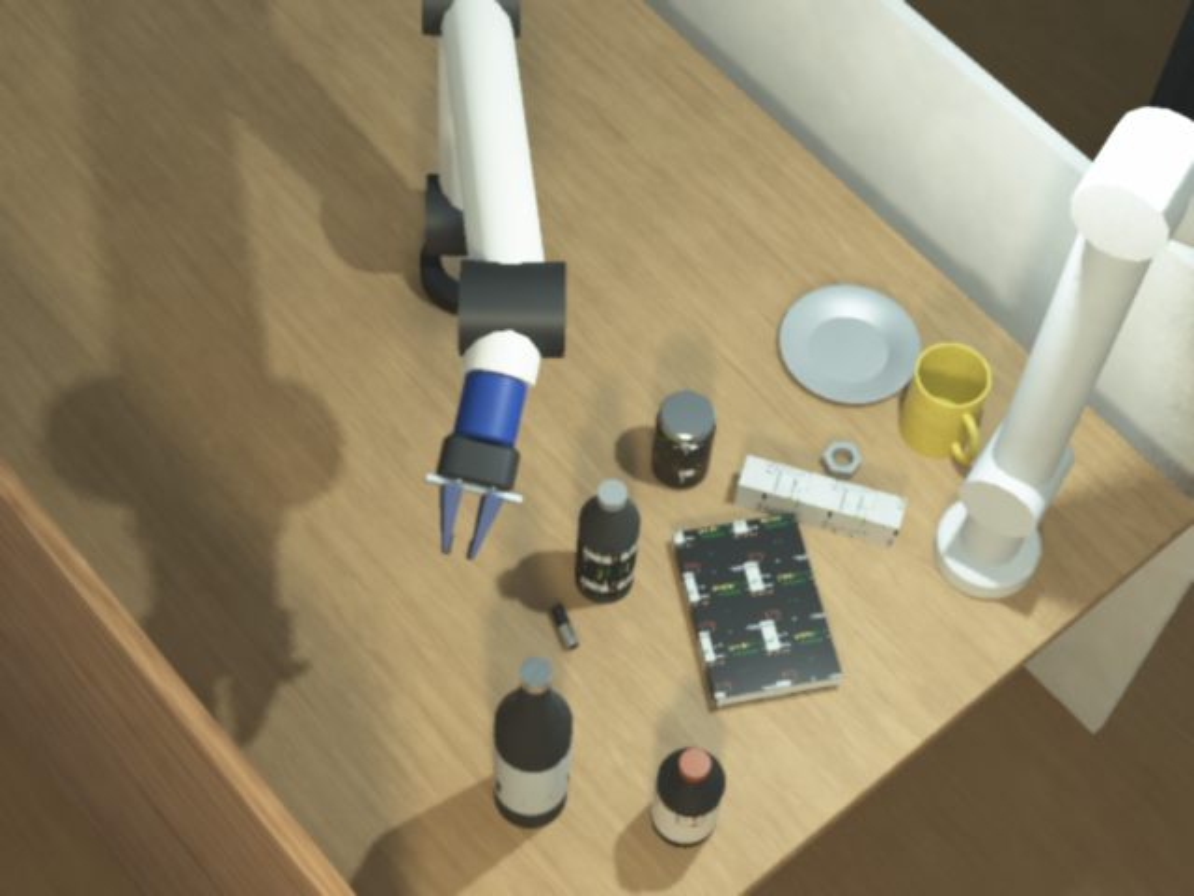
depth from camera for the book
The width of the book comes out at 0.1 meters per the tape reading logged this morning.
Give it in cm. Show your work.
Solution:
Real size = 10.0 cm, as given
Endpoints: (692, 625), (817, 593)
Size in pixels = sqrt((817 - 692)**2 + (625 - 593)**2) = 129 px
Focal length ~ 2140 px
Depth = focal length * real size / size in pixels = 2140 * 10.0 / 129 = 165.9 cm
